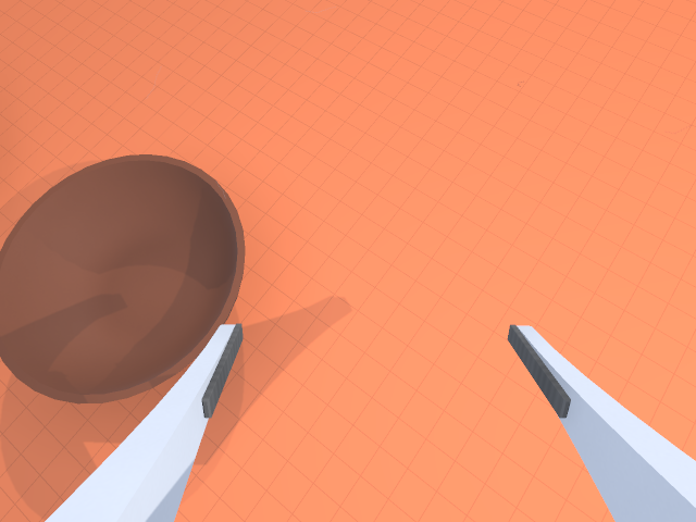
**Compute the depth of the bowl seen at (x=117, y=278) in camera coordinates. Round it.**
19 cm, roughly.

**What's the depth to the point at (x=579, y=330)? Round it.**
Estimated at 17 cm.

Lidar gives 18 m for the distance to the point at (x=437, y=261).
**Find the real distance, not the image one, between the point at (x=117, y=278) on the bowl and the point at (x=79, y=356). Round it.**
It comes to 4 cm.

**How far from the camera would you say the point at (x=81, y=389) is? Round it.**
That's 15 cm.

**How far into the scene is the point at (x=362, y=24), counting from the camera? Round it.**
24 cm or so.

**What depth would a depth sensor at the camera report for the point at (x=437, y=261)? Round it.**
That 18 m doesn't fit this picture. I'd estimate 18 cm.

